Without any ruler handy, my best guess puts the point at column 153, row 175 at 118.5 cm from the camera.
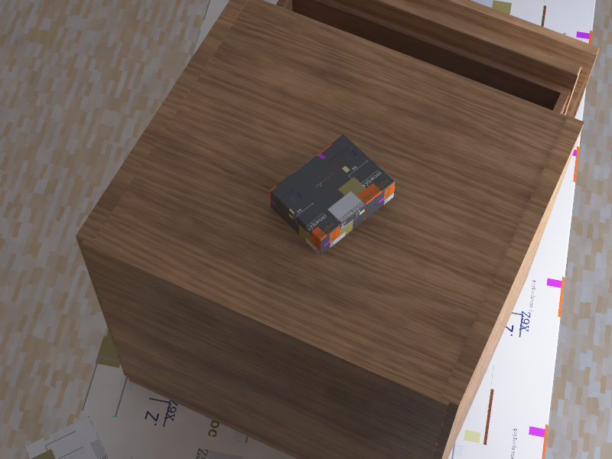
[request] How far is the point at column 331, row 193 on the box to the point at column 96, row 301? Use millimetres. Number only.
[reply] 1100
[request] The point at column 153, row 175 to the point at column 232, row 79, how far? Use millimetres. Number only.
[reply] 130
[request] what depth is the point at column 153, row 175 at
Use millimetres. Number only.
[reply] 1114
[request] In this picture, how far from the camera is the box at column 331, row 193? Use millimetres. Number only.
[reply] 1070
